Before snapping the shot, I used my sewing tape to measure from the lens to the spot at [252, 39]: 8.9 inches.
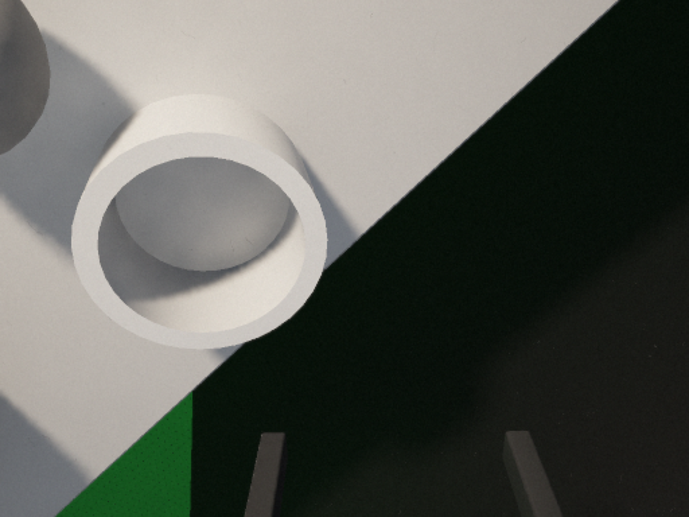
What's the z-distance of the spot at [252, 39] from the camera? It's 8.9 inches away.
